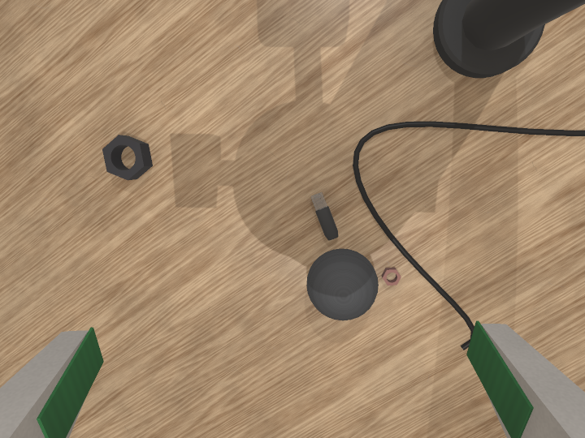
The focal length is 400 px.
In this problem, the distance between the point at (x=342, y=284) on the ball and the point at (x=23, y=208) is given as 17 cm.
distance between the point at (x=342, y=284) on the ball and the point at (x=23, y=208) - 17 cm.
